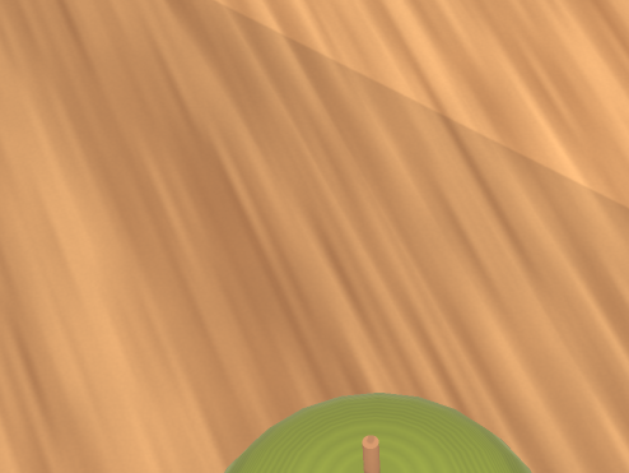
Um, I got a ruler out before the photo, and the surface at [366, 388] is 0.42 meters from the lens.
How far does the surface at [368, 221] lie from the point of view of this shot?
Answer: 0.448 meters
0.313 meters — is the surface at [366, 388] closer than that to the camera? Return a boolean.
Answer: false
